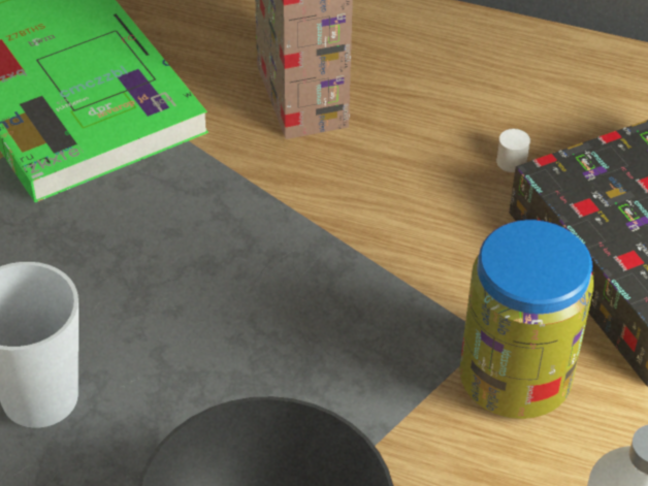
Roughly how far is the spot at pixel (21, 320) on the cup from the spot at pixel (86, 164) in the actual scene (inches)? 8 inches
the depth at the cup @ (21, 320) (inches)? 45 inches
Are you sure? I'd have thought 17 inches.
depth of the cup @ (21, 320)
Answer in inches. 45 inches
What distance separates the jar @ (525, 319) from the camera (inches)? 42 inches
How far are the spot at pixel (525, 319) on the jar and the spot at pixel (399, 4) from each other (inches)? 20 inches
